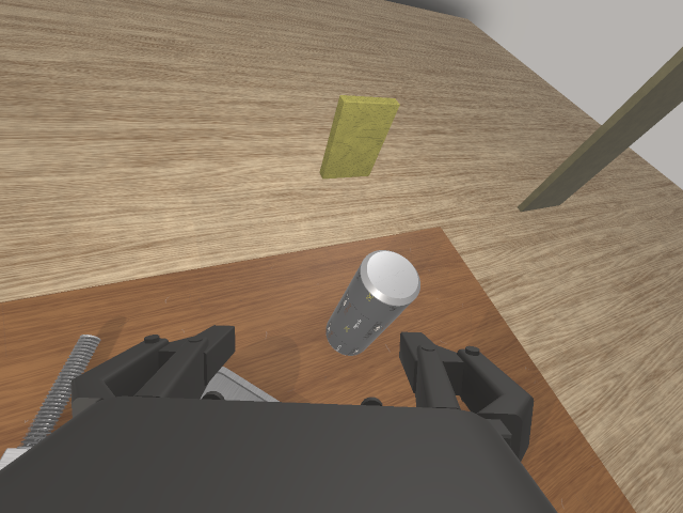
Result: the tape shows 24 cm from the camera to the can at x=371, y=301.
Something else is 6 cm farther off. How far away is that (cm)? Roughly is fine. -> 30 cm
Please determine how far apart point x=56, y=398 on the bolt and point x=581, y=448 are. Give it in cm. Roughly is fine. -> approximately 52 cm
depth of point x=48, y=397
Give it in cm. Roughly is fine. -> approximately 24 cm
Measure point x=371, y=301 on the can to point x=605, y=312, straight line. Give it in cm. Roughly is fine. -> approximately 205 cm
